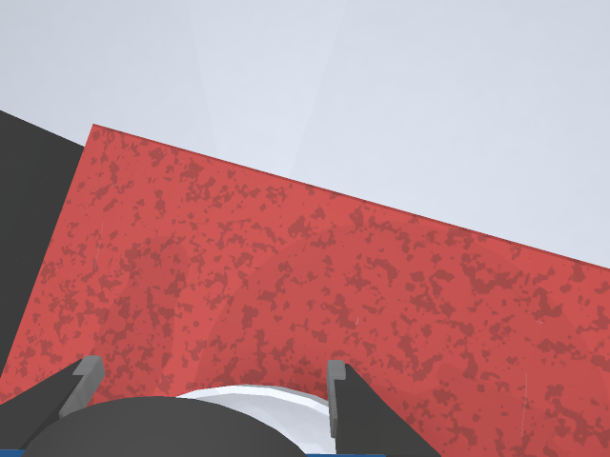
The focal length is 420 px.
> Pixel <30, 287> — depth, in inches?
25.4 inches
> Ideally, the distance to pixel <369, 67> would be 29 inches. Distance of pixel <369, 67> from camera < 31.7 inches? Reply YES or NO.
NO
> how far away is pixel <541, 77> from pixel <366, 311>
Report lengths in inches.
42 inches
